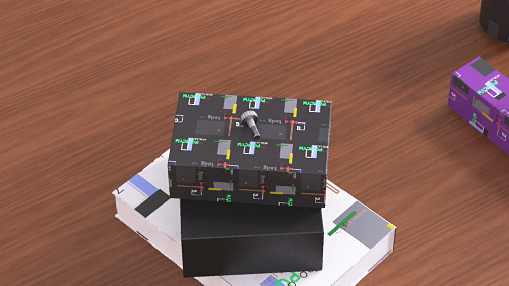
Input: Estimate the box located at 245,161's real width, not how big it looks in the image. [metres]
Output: 0.09
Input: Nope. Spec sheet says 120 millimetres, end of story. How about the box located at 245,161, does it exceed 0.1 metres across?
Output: yes
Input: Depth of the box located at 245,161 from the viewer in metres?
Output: 1.59
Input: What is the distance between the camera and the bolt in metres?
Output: 1.61
